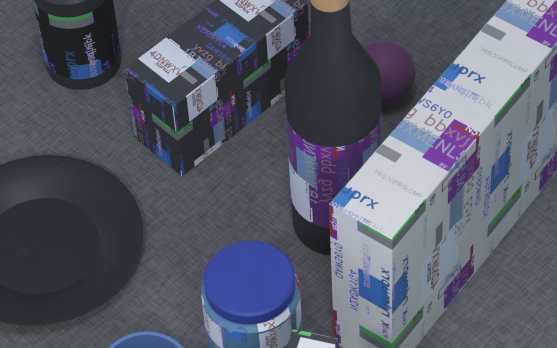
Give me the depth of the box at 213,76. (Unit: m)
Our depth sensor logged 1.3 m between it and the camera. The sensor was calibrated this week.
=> 1.3 m
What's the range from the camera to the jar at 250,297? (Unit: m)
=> 1.16 m
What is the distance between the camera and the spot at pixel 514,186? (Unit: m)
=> 1.27 m
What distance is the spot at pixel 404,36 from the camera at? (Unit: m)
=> 1.4 m
